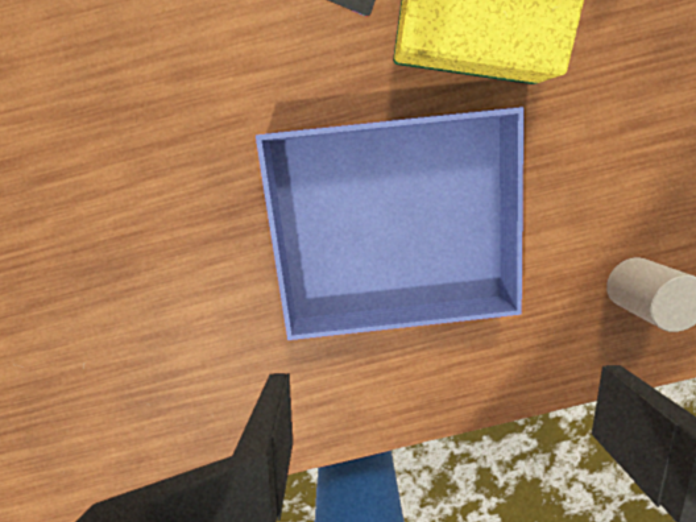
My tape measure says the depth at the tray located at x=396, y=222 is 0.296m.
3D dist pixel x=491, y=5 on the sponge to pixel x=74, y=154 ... 0.298m
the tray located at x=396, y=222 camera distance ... 0.296m
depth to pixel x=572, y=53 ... 0.269m
